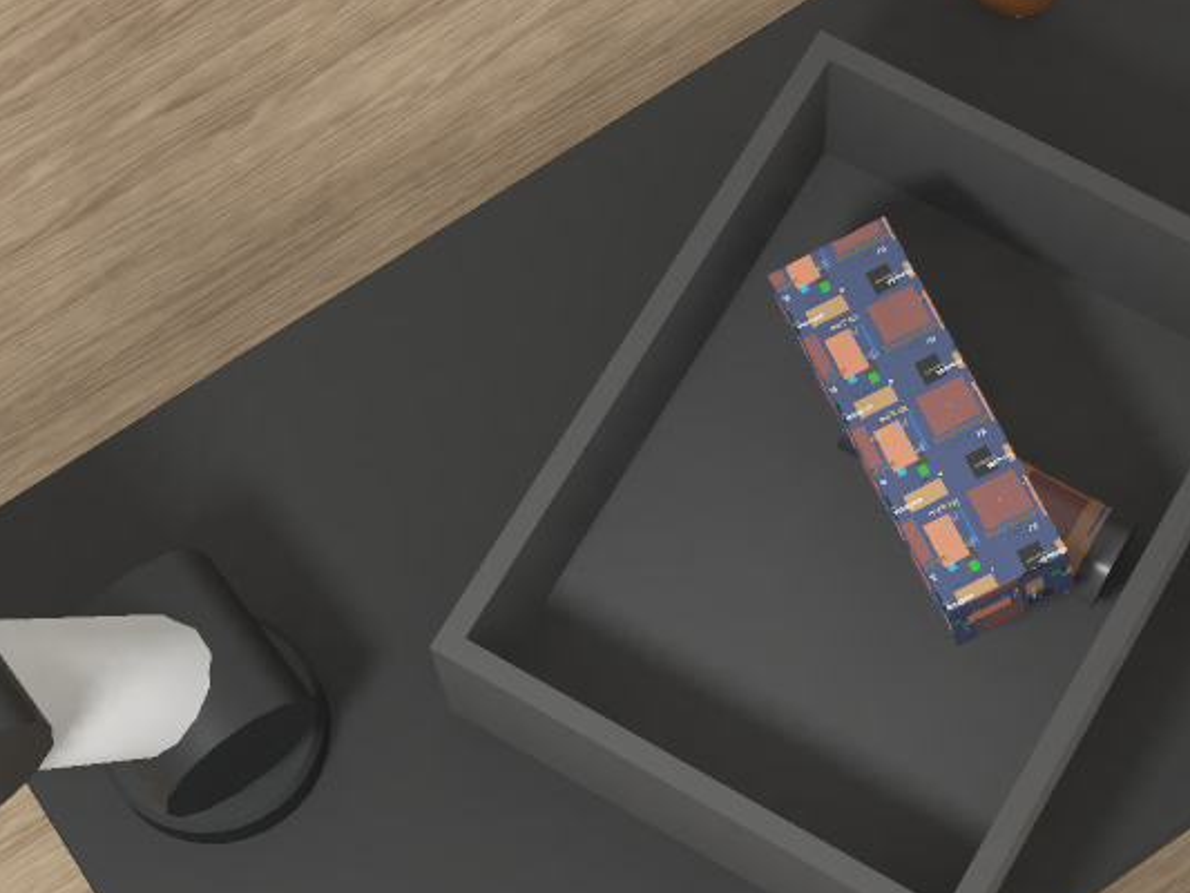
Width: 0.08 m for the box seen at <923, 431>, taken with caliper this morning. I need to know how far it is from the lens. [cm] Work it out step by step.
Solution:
Real span = 8.0 cm (given)
Edge pixels: (862, 462), (983, 398)
Span in the image = √((983 - 862)² + (462 - 398)²) = 137 px
Focal length ≈ 3150 px
Distance = focal length · real span / span in the image = 3150 · 8.0 / 137 = 183.9 cm
